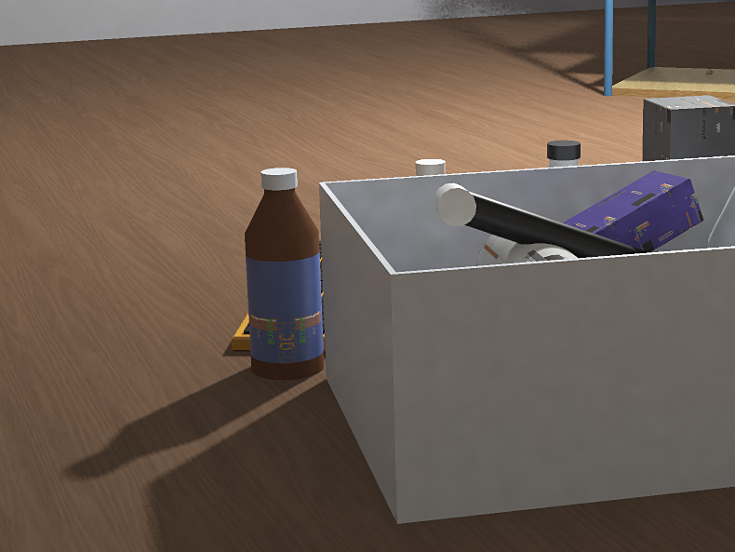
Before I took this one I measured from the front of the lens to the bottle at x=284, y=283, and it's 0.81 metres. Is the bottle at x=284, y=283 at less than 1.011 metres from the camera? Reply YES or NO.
YES
